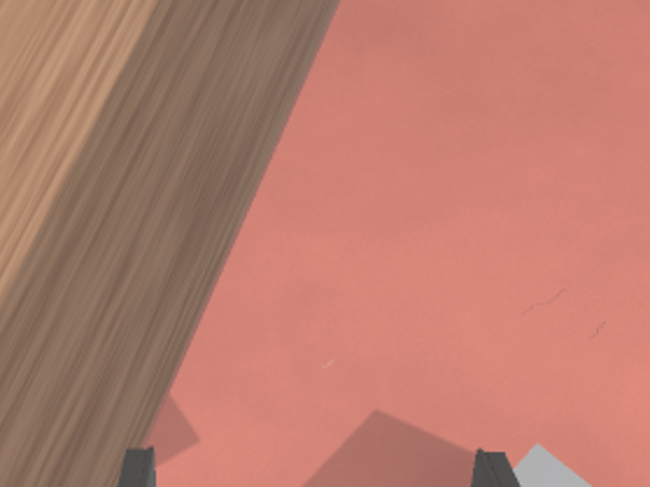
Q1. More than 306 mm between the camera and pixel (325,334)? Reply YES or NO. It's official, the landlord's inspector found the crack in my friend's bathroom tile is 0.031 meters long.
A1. NO.

